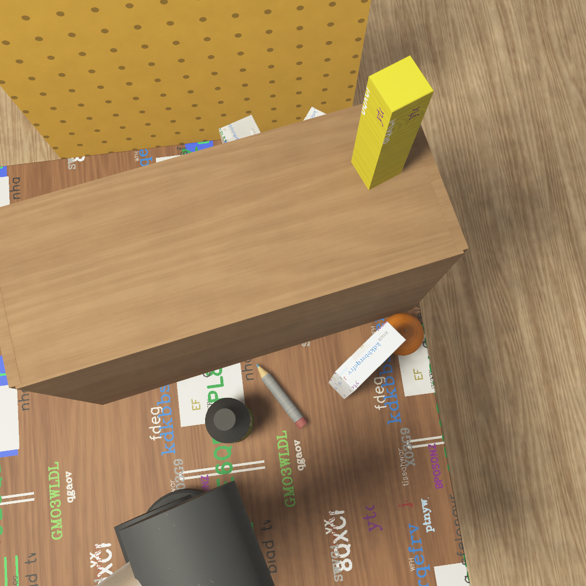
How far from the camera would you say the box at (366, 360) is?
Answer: Around 33.9 inches
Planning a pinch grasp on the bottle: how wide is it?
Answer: Around 2.7 inches
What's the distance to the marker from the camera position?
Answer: Around 39.8 inches
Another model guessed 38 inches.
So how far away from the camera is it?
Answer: Around 39.8 inches
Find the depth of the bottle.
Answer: Around 35 inches
